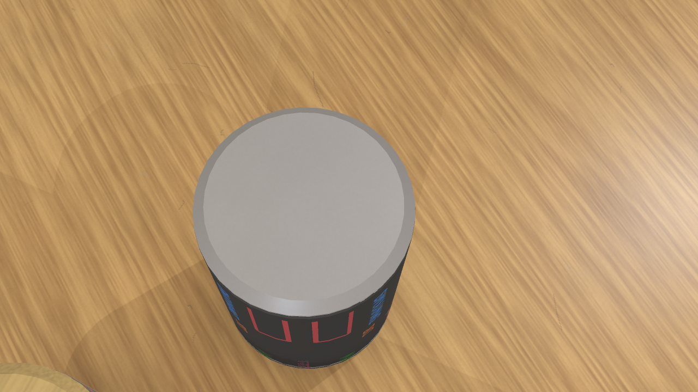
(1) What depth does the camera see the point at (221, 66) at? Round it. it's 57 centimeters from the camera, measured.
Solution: 57 centimeters
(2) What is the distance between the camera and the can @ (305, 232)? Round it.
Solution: ~37 centimeters
